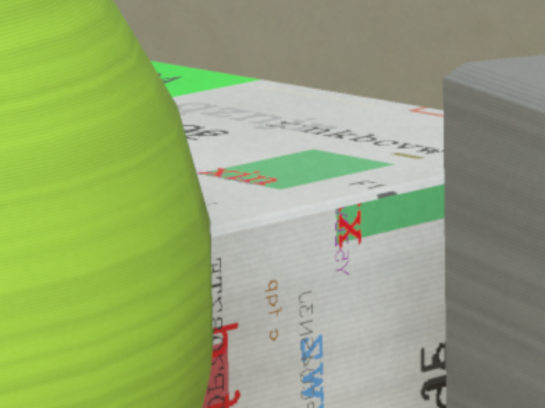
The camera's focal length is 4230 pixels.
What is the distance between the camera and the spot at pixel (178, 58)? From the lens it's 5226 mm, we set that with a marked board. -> 5226 mm.
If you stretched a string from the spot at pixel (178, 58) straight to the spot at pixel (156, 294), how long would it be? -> I get 4849 mm.
